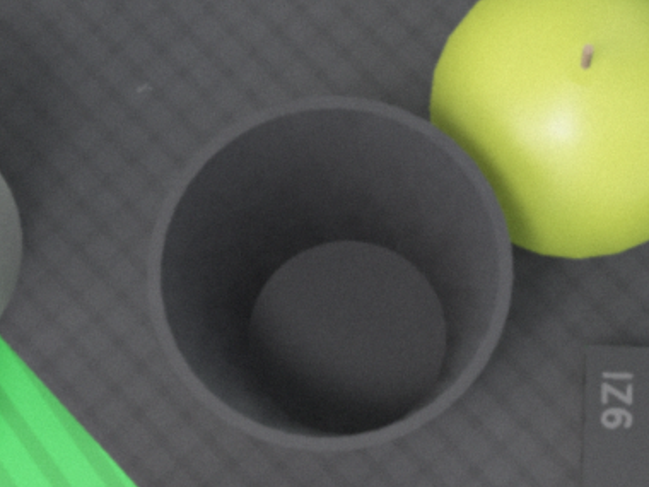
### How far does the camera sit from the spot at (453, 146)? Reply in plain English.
That's 43.3 centimeters.

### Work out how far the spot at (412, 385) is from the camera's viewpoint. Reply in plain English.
It's 49.2 centimeters away.

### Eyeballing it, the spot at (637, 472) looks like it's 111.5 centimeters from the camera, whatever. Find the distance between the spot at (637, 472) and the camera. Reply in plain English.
That's 47.5 centimeters.

